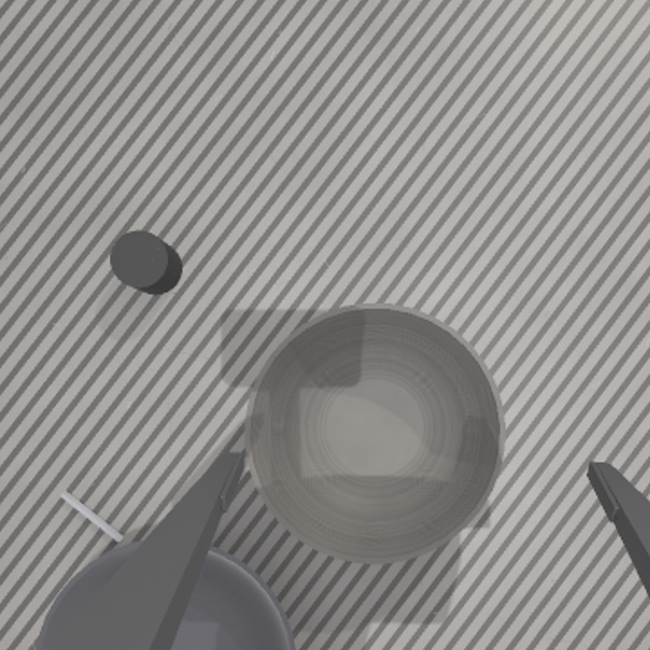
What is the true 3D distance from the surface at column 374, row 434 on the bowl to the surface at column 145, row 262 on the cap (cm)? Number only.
16.5
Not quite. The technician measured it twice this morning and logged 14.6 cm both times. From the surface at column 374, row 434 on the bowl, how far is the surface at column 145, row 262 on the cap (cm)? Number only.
14.6
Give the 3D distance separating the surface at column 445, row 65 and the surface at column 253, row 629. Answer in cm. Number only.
32.1
